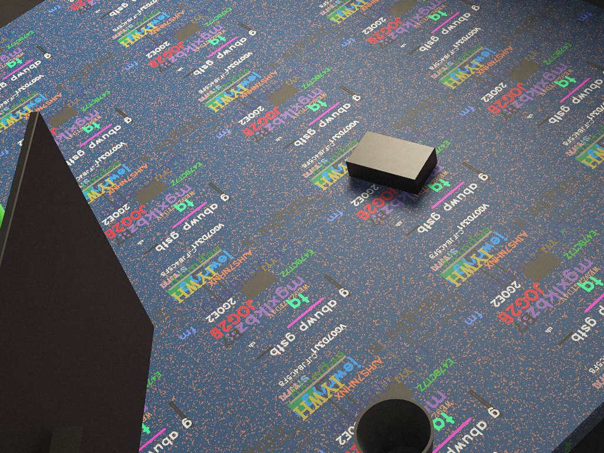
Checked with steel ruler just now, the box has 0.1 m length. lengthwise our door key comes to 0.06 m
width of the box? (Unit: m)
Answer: 0.06
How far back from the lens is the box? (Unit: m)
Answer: 1.27
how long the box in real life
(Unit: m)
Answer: 0.1
